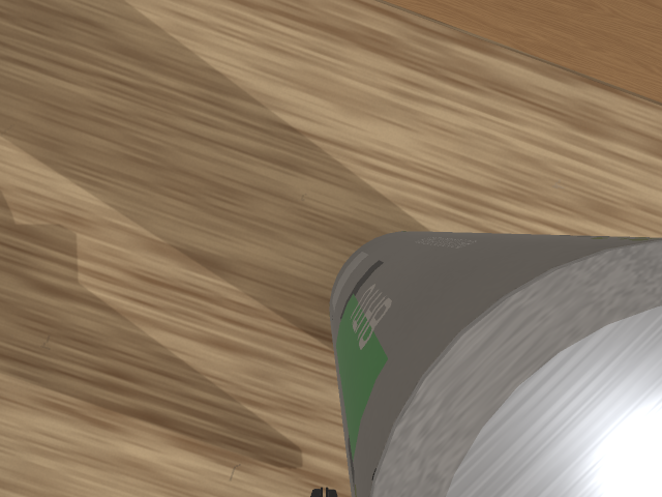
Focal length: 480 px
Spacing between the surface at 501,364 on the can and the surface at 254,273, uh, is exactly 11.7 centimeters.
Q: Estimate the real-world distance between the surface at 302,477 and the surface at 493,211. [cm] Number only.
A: 9.8
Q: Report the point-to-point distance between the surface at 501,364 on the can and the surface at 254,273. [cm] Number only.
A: 11.7
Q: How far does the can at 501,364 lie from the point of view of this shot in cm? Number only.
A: 3.1
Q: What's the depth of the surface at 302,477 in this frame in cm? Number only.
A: 14.6
